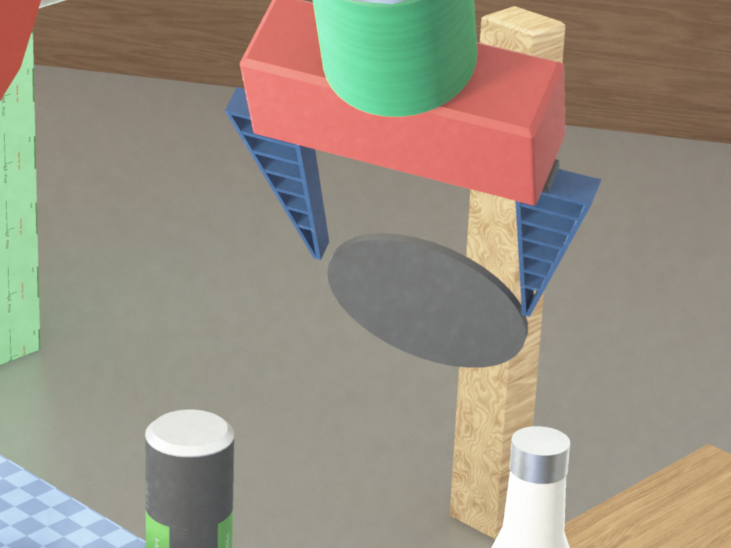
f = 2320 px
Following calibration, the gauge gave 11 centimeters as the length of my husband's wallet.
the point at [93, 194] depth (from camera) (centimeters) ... 419
